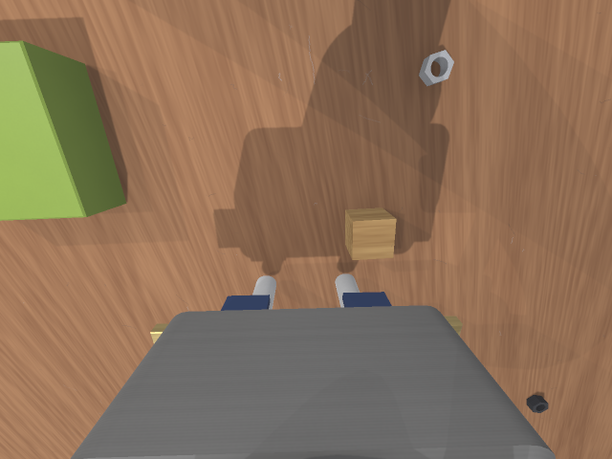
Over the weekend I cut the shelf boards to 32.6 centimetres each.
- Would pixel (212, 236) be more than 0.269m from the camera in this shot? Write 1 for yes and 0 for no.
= 0
